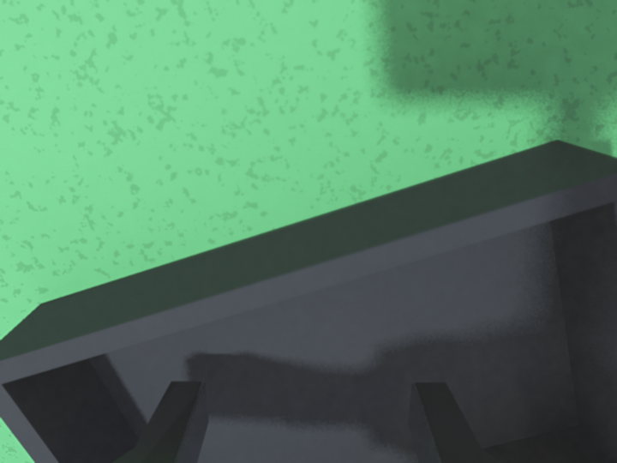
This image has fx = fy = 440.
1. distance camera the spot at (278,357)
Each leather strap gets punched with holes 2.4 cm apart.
15.2 cm, roughly.
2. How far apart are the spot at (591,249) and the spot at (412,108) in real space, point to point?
About 6.1 cm, straight-line.
